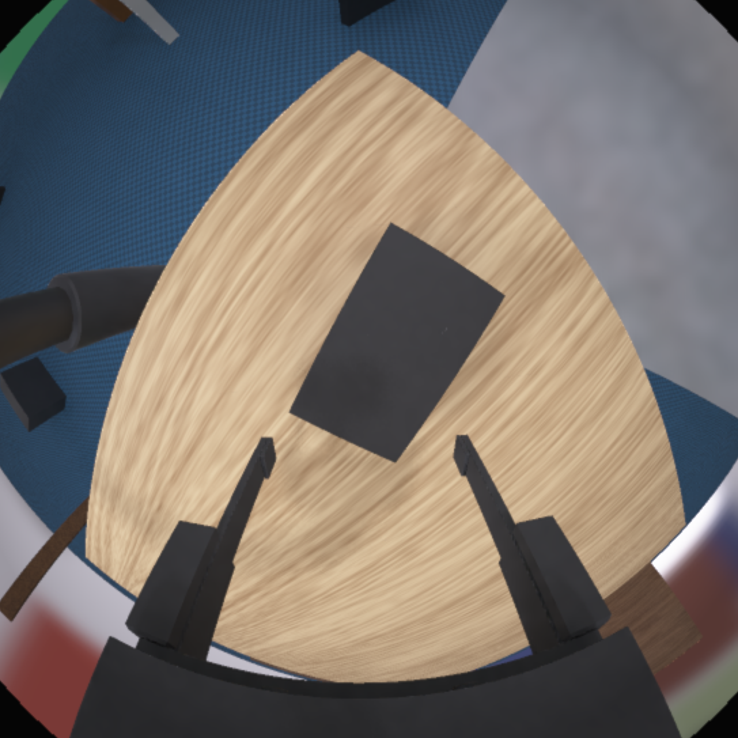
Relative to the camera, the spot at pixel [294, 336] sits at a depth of 23.8 centimeters.
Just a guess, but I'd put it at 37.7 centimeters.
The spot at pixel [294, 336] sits 23.8 centimeters from the camera.
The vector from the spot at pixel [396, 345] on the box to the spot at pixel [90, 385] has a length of 193.5 centimeters.
